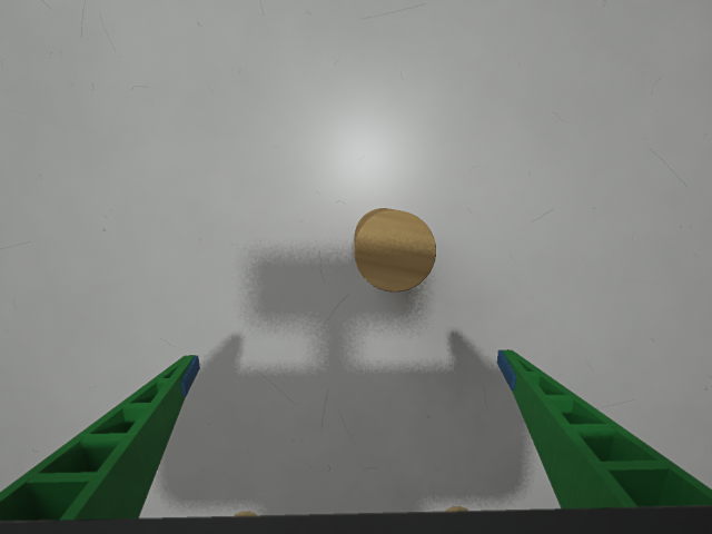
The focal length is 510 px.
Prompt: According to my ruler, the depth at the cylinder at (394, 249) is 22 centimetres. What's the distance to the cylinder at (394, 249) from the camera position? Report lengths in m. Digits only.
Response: 0.22

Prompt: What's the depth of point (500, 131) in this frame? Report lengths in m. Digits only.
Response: 0.306

